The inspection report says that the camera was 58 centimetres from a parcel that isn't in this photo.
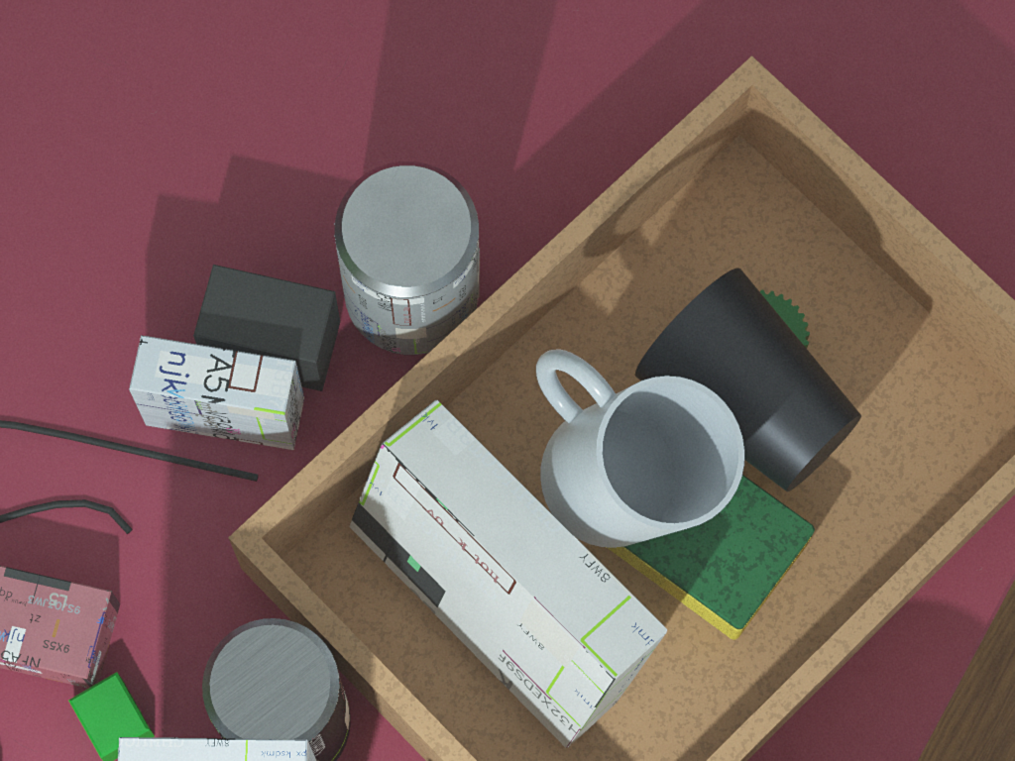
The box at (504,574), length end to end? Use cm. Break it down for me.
Distance from the camera ≈ 133.2 cm
Edge pixels: (379, 451), (622, 694)
Apparent size = √((622 − 379)² + (694 − 451)²) = 344 px
Focal length ≈ 2640 px
Real size = distance from the camera × apparent size ÷ focal length = 133.2 × 344 ÷ 2640 = 17.4 cm
